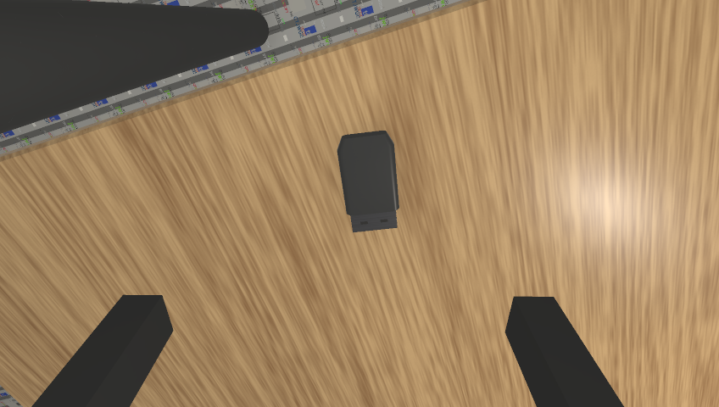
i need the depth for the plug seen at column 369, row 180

~185 millimetres.

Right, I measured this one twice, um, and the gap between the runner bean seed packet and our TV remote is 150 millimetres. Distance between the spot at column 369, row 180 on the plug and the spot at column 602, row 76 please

~115 millimetres.

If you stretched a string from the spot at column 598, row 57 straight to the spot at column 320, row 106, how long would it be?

~125 millimetres.

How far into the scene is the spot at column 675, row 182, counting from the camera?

~196 millimetres.

